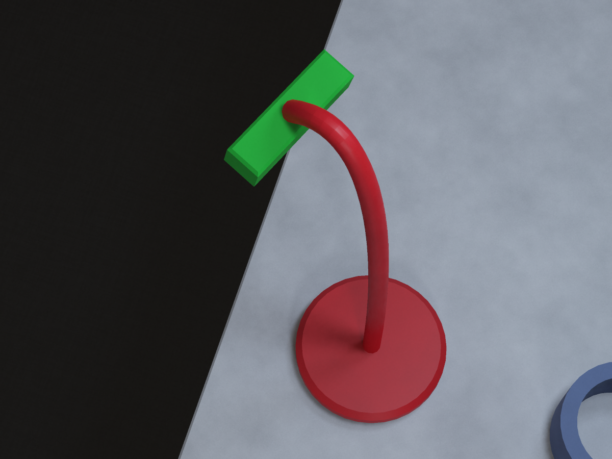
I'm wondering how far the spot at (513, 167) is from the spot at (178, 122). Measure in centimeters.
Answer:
approx 103.7 centimetres
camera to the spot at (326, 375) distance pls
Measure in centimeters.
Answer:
Close to 113.5 centimetres.
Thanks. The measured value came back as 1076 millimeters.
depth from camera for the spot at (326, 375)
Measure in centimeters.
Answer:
It's 107.6 centimetres, as stated.
